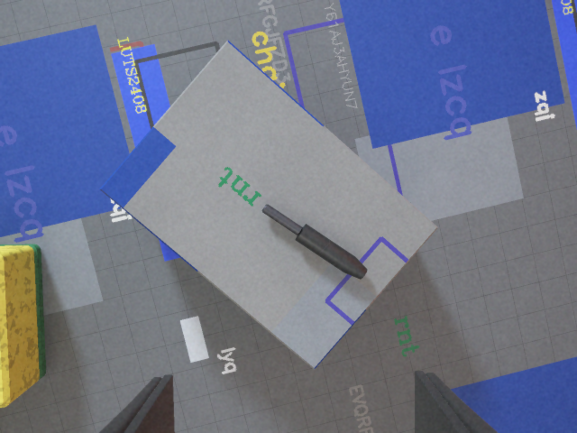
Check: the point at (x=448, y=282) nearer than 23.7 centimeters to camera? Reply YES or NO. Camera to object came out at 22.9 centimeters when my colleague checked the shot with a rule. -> YES
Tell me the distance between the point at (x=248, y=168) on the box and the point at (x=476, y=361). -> 16.1 centimeters
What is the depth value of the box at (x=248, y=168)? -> 17.2 centimeters
